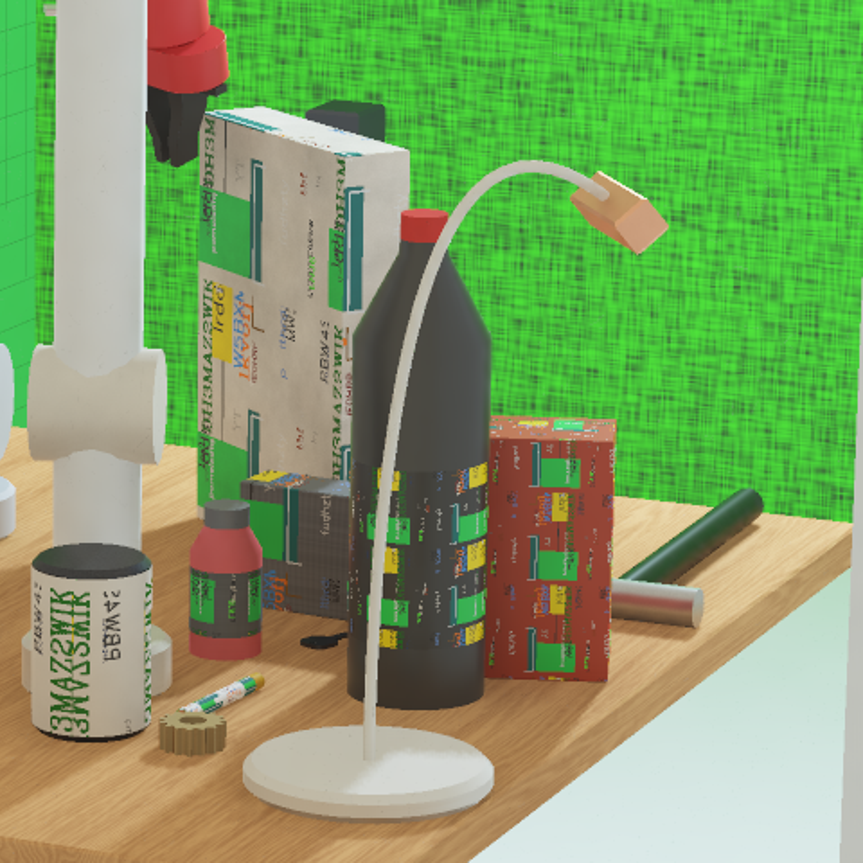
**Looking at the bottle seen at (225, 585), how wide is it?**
~0.05 m

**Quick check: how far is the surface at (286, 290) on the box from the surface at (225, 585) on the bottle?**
~0.31 m

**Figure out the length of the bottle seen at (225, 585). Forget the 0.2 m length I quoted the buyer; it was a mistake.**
~0.1 m

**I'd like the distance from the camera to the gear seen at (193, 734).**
~3.09 m

